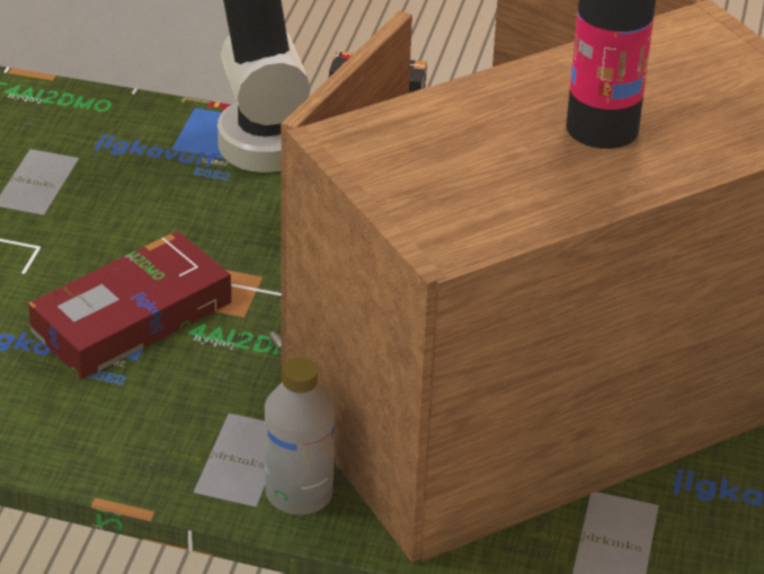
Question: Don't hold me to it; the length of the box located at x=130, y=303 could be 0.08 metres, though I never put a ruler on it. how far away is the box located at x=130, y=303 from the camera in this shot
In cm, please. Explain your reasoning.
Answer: Actual size ≈ 18.8 cm
Opposite edges: (47, 345), (214, 261)
Apparent size = √((214 - 47)² + (345 - 261)²) = 187 px
Focal length ≈ 1980 px
Depth = focal length · actual size / apparent size = 1980 · 18.8 / 187 = 199.1 cm
